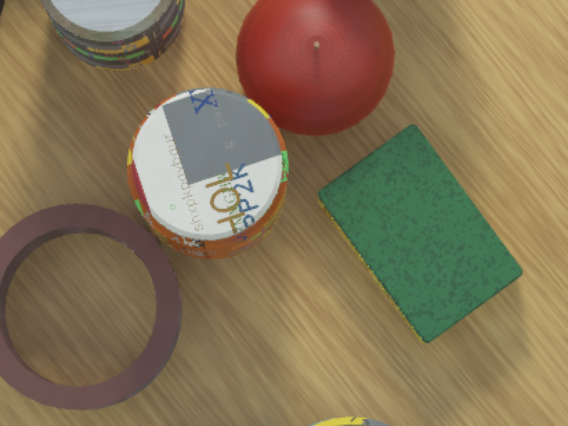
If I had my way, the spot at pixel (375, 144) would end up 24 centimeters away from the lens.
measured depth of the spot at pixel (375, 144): 147 centimeters
